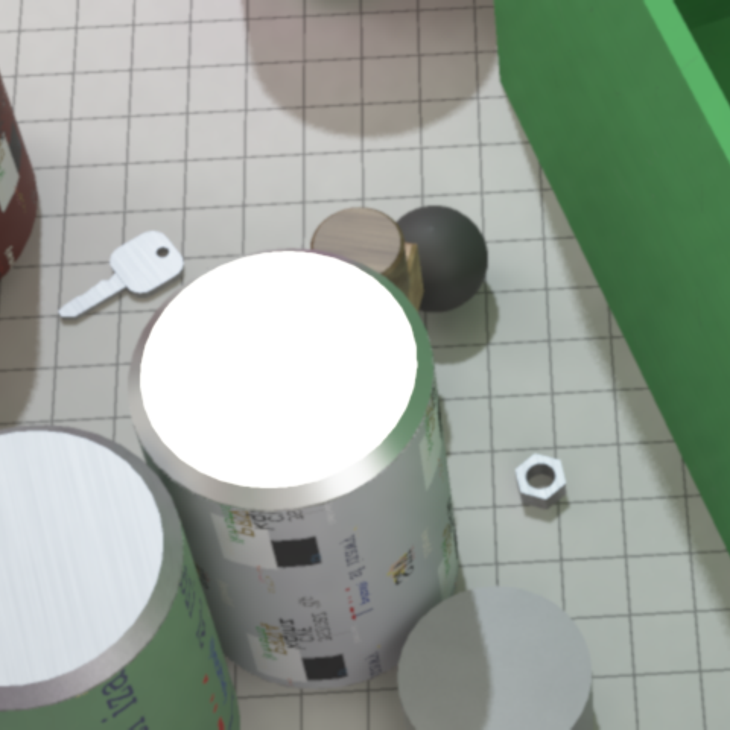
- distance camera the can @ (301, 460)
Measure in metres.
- About 0.611 m from the camera.
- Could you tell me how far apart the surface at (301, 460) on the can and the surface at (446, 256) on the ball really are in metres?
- I get 0.141 m.
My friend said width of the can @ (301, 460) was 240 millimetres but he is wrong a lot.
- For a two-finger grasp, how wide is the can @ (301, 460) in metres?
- About 0.067 m.
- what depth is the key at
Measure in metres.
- Maybe 0.767 m.
